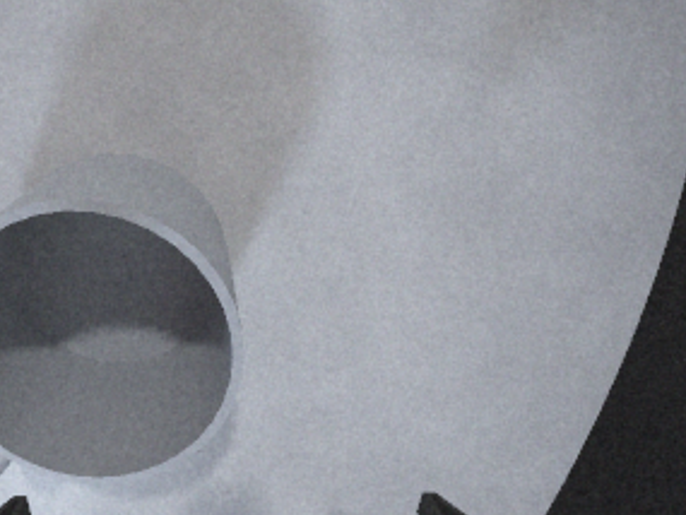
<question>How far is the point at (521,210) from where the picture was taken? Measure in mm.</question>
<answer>240 millimeters</answer>
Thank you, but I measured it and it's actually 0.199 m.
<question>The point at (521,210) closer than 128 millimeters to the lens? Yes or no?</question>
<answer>no</answer>
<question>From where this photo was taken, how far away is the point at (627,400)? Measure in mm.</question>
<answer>464 millimeters</answer>
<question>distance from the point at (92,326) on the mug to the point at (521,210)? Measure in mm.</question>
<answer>152 millimeters</answer>
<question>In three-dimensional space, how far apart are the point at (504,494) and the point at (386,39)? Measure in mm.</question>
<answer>199 millimeters</answer>
